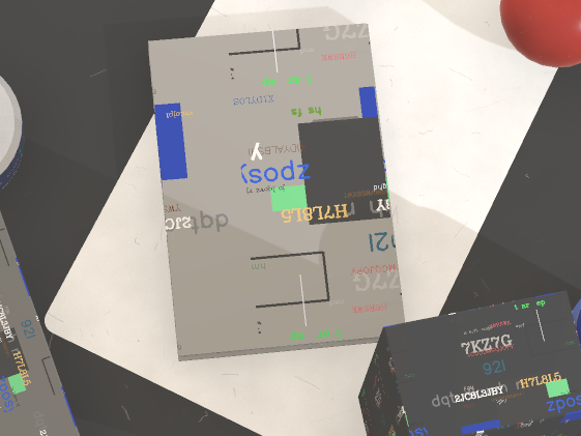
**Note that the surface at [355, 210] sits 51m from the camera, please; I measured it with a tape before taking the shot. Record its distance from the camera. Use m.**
51m can't be right. It looks like about 1.46m.

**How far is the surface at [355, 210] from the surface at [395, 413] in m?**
0.19m

